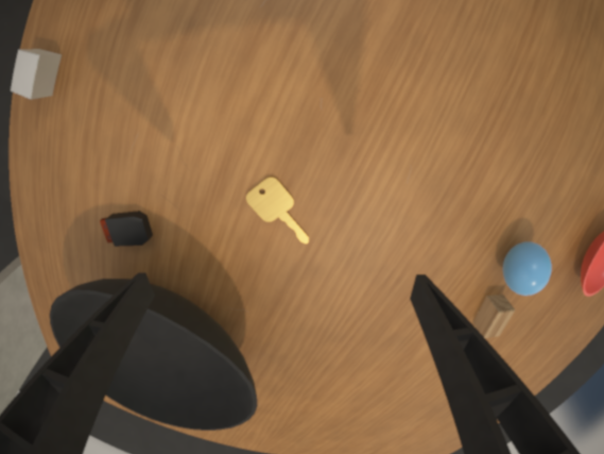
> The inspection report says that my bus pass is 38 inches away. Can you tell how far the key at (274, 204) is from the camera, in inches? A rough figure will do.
approximately 7 inches
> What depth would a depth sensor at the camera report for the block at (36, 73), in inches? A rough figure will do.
approximately 4 inches
